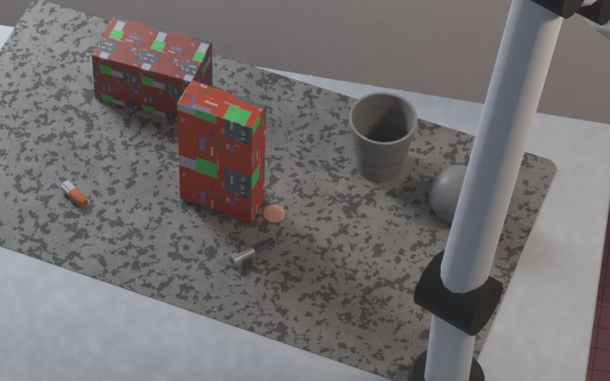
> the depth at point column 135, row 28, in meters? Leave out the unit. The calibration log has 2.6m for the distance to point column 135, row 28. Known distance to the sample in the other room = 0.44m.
2.6
